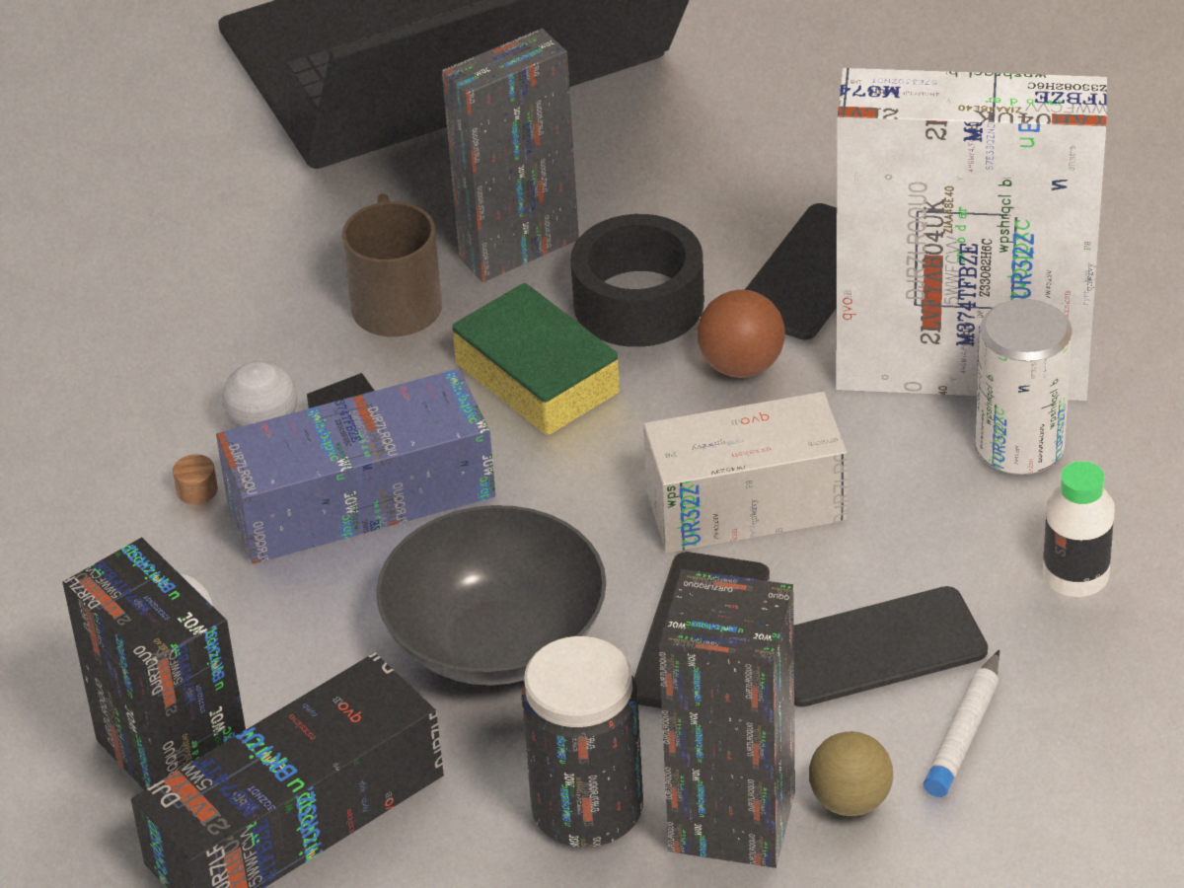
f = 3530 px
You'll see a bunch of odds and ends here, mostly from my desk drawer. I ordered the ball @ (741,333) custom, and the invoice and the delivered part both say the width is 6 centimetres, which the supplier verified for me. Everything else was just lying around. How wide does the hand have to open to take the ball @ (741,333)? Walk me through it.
True size ≈ 6.0 cm (from the question)
No estimate is needed, so the answer is 6.0 cm.
